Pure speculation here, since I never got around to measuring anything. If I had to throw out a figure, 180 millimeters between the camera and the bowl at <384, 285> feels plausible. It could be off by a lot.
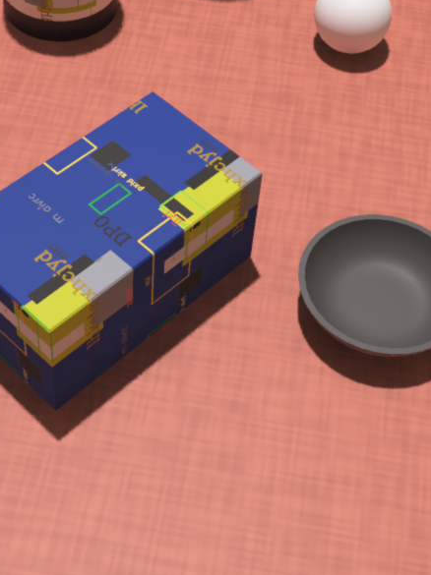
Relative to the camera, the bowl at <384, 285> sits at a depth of 543 millimeters.
